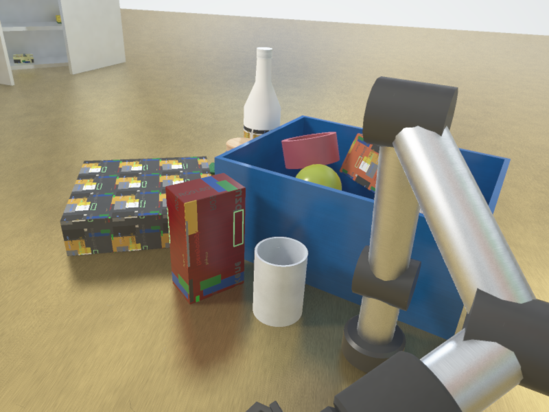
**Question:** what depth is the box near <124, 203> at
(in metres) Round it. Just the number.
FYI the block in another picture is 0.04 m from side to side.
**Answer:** 0.75

